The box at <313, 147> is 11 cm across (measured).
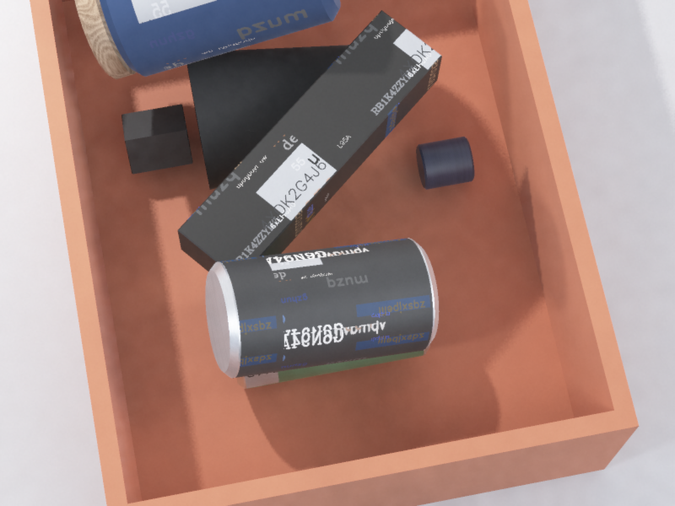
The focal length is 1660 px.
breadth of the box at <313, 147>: 11 cm.
